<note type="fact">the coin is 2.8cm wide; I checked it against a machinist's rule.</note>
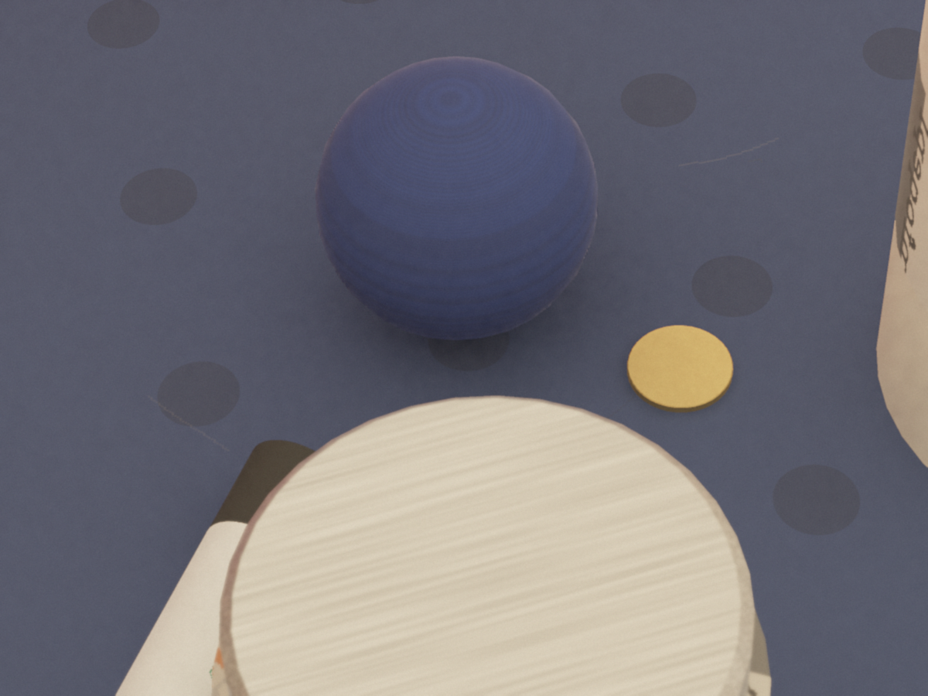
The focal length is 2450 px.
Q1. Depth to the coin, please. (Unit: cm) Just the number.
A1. 65.4

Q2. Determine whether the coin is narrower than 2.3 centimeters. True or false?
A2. false

